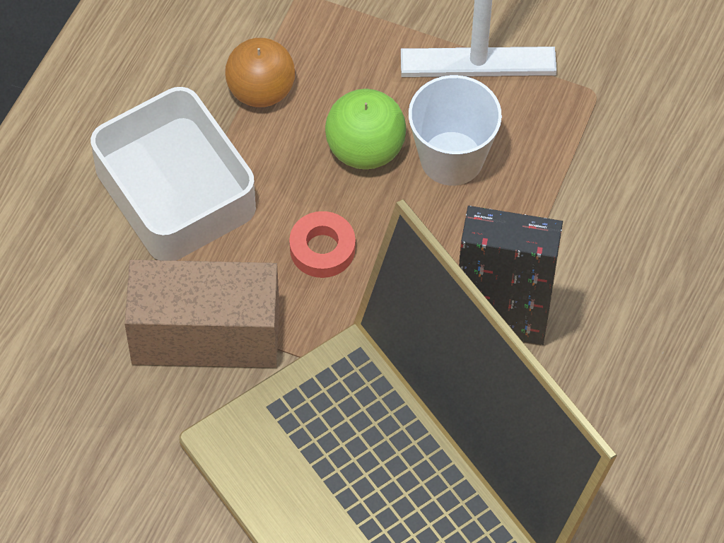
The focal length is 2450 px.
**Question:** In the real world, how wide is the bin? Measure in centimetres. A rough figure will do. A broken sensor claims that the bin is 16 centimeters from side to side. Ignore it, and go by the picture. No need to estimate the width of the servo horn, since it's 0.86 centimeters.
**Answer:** 13

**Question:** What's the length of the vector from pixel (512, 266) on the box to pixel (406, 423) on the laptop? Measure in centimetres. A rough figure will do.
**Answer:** 19

